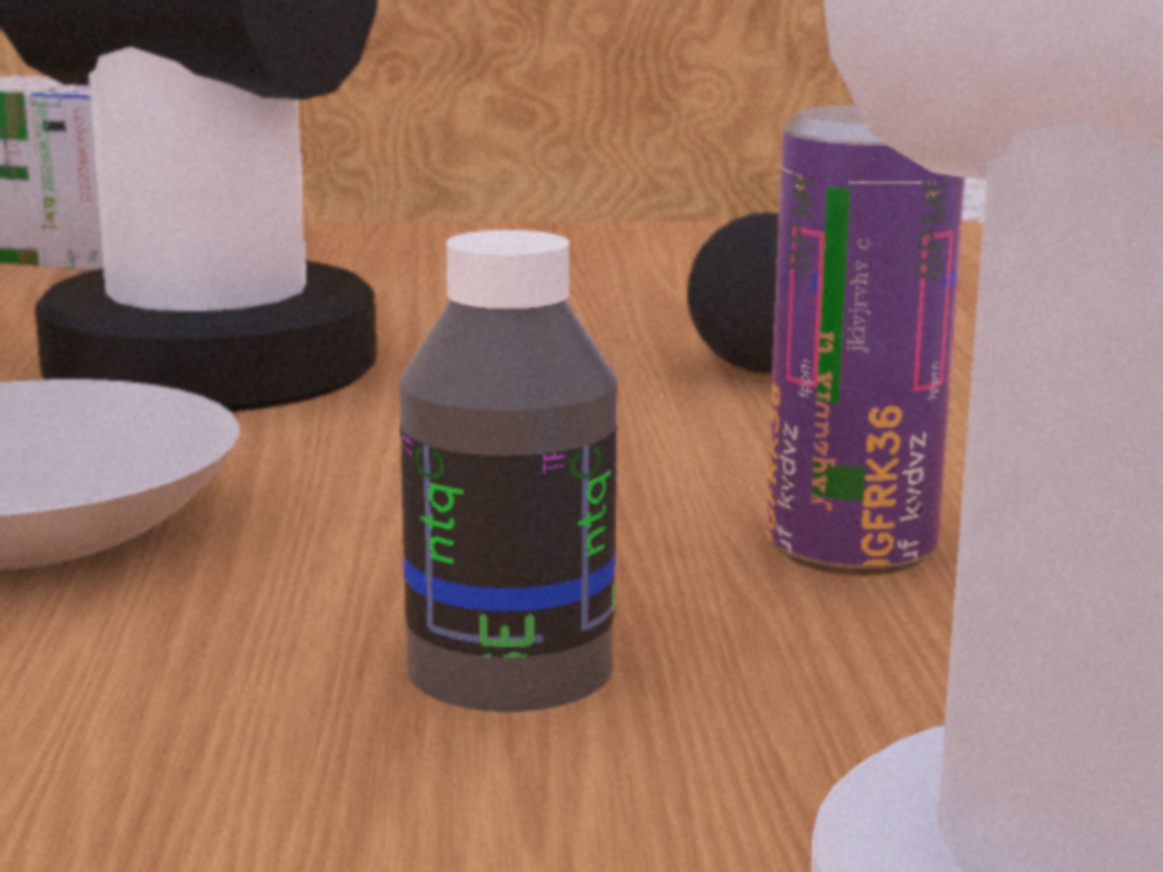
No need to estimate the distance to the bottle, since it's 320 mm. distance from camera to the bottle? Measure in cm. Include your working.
Distance = 32.0 cm (as stated)
There's nothing to calculate: the depth is 32.0 cm.
